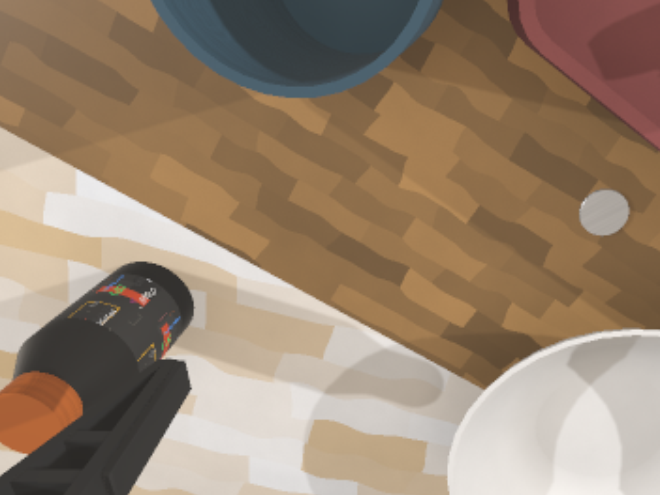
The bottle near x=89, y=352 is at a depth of 0.254 m.
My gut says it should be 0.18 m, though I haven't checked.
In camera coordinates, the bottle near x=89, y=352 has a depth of 0.254 m.
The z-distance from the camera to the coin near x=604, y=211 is 0.251 m.
